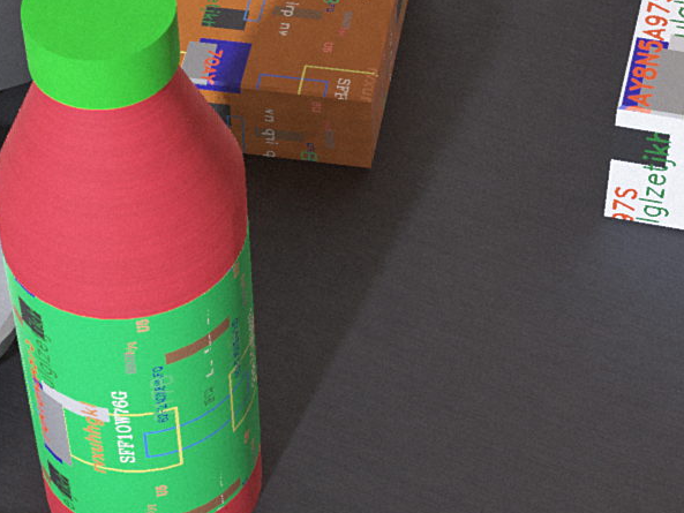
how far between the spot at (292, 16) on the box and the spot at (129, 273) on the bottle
18.3 cm
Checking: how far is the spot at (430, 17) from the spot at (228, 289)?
20.5 cm
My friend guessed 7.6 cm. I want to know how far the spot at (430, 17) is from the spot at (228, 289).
20.5 cm
